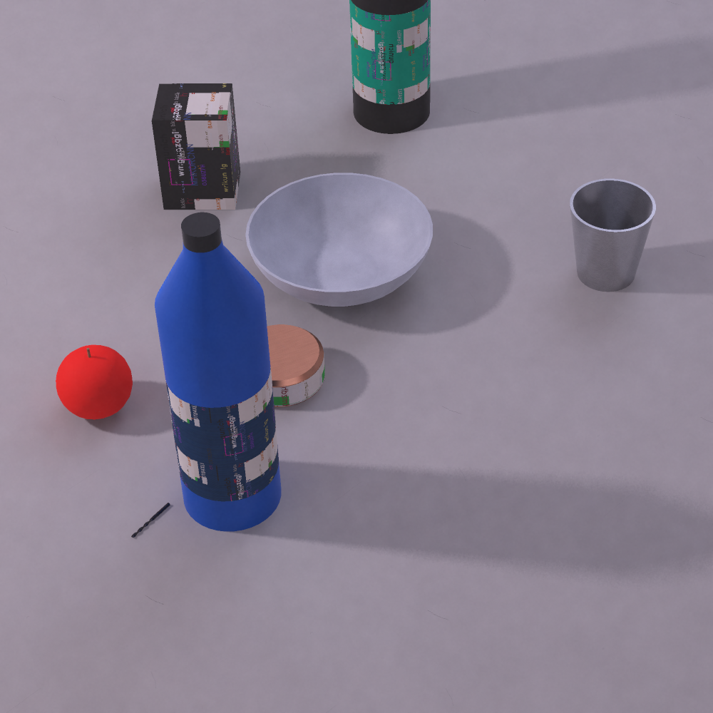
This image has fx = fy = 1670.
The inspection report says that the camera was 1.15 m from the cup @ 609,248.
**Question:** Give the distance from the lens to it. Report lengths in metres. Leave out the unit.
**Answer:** 1.15

